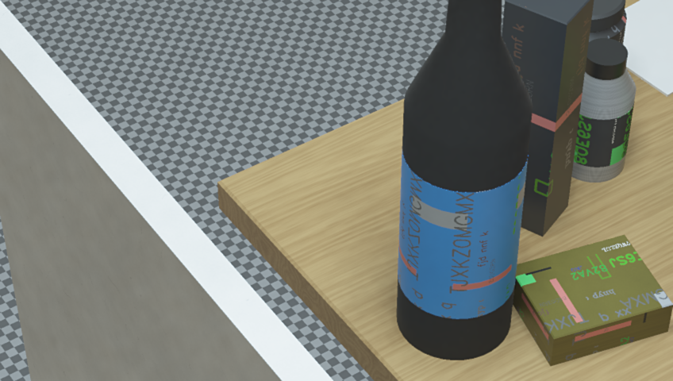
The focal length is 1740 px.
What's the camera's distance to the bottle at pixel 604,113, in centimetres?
~120.5 centimetres

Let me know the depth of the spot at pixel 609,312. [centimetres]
~112.1 centimetres

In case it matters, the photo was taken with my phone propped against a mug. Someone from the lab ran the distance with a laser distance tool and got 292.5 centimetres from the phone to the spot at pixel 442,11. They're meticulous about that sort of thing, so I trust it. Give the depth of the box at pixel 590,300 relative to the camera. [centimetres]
~112.9 centimetres

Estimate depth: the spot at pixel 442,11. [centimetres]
292.5 centimetres

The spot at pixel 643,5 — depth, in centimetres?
~139.7 centimetres

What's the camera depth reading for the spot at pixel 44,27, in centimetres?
~289.4 centimetres

